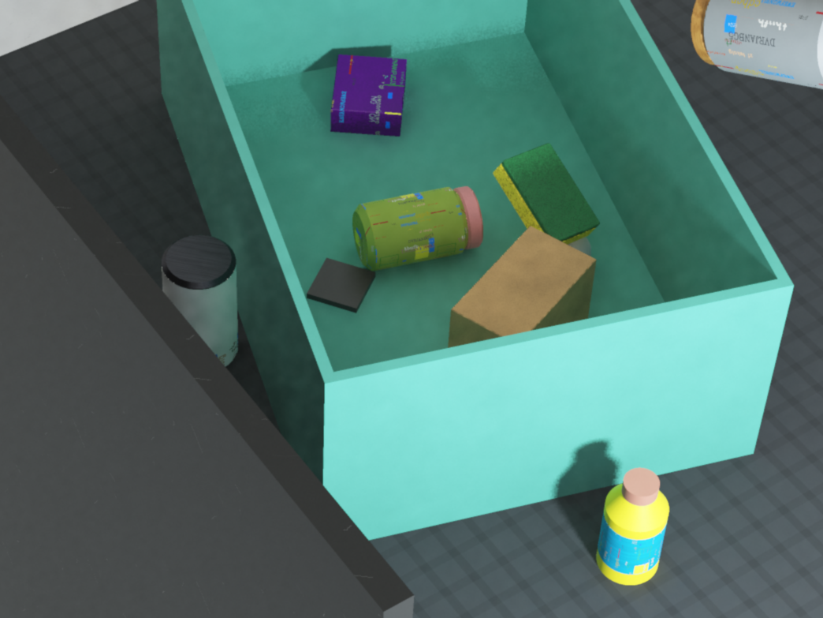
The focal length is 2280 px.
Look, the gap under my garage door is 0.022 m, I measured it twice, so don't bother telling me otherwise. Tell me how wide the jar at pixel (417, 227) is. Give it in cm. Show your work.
Depth ≈ 214.7 cm
Endpoints: (411, 194), (424, 260)
Apparent size = sqrt((424 - 411)^2 + (260 - 194)^2) = 67 px
Actual size = depth * apparent size / focal length = 214.7 * 67 / 2280 = 6.3 cm
